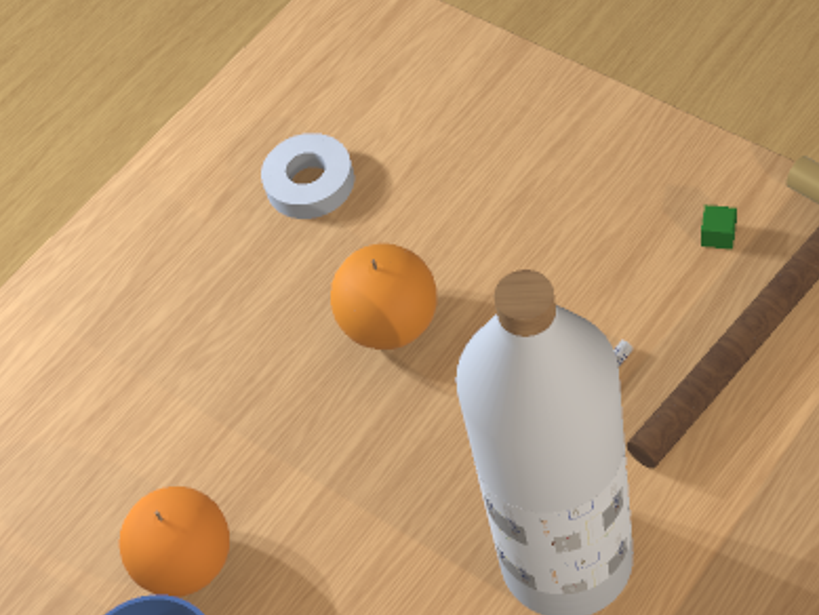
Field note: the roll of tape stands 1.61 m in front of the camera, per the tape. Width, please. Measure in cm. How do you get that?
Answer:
Distance from the camera ~ 161.0 cm (your figure)
Edges: (265, 190), (351, 161)
Span in the image = sqrt((351 - 265)**2 + (190 - 161)**2) = 91 px
Focal length ~ 1550 px
Real span = distance from the camera * span in the image / focal length = 161.0 * 91 / 1550 = 9.5 cm
